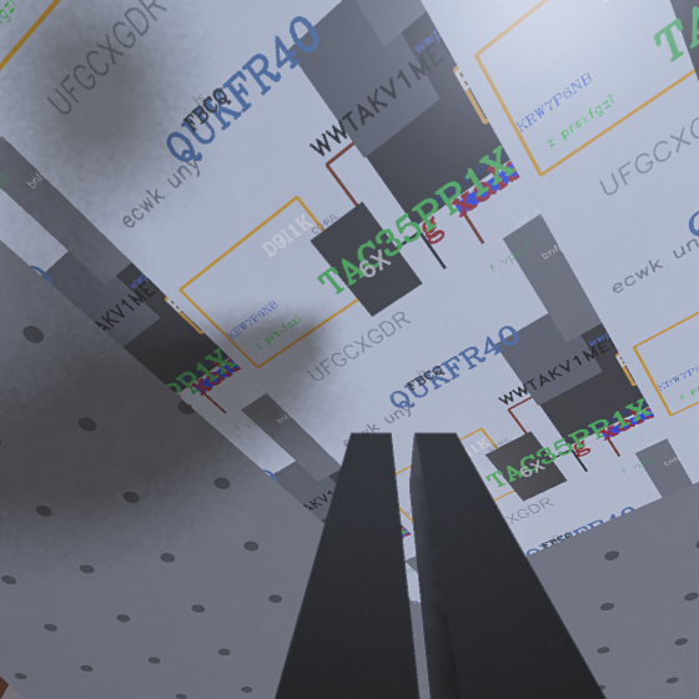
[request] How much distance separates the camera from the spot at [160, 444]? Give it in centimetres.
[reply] The camera is 20.9 centimeters from the spot at [160, 444].
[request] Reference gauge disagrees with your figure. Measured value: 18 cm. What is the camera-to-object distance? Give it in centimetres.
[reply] The depth is 18 centimeters.
